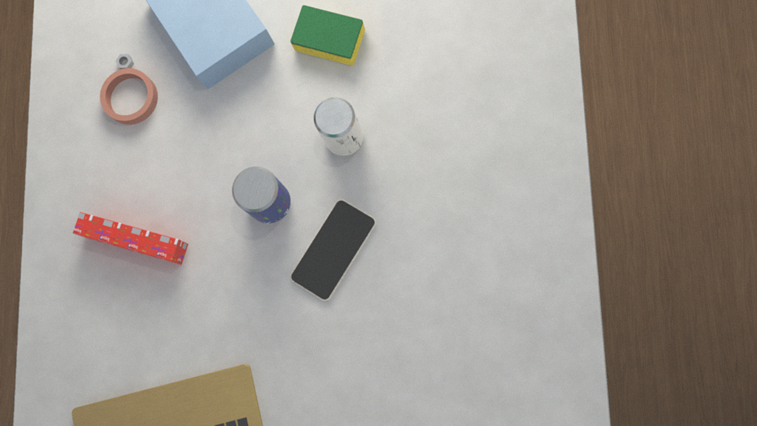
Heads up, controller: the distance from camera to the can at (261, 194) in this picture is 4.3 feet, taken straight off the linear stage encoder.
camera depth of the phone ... 4.5 feet.
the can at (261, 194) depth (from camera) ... 4.3 feet.
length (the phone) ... 0.5 feet.
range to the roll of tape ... 4.8 feet.
